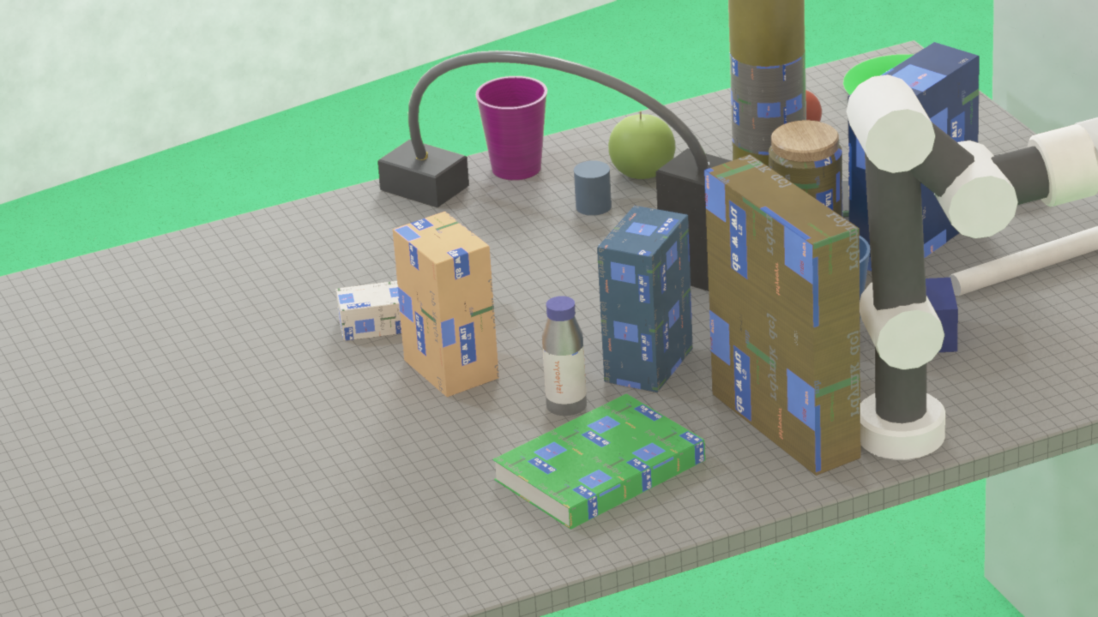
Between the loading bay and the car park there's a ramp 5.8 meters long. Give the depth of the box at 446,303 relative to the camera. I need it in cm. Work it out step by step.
Physical span: about 19.3 cm
Opposite edges: (438, 213), (454, 393)
Apparent span = sqrt((454 - 438)^2 + (393 - 213)^2) = 181 px
Focal length: about 3280 px
Distance from the camera = focal length * physical span / apparent span = 3280 * 19.3 / 181 = 349.7 cm
